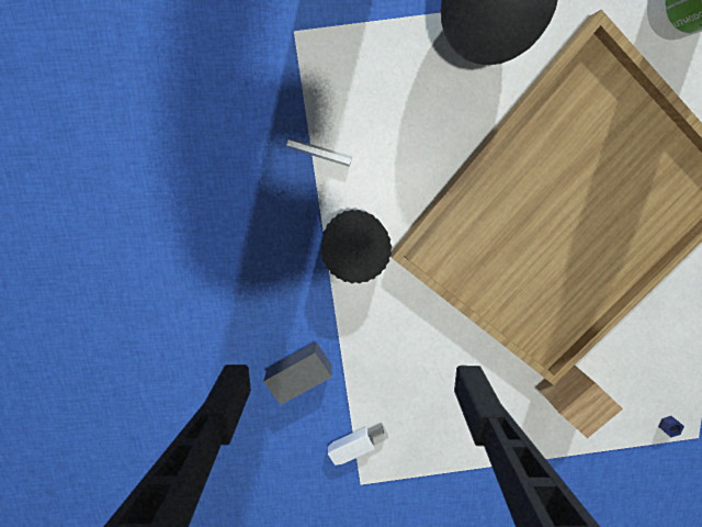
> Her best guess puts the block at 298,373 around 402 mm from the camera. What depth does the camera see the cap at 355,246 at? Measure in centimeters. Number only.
26.9
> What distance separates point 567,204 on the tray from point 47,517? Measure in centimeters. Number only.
54.6
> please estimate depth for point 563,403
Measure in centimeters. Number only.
30.7
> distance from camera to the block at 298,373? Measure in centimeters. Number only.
30.4
